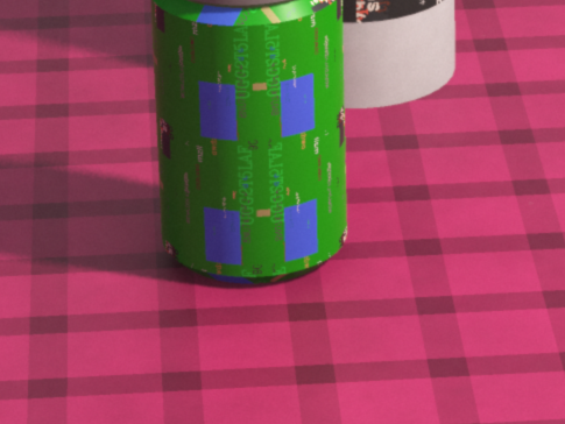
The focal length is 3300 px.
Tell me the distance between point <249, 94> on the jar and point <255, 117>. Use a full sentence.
The Euclidean distance from point <249, 94> on the jar to point <255, 117> measures 0.9 cm.
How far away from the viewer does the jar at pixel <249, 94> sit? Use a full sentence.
The jar at pixel <249, 94> is at a depth of 123.1 cm.
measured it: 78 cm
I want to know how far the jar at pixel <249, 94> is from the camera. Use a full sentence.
Along the camera's viewing axis, the jar at pixel <249, 94> is 78 cm out.
